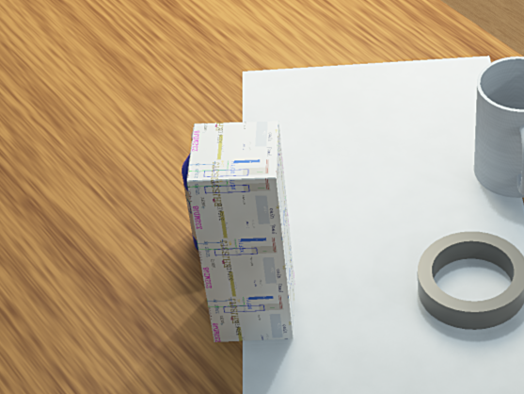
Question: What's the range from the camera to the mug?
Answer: 123.1 centimetres.

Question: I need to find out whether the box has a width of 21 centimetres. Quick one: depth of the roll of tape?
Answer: About 114.5 centimetres from the camera.

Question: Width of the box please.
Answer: Looks like 7.7 centimetres.

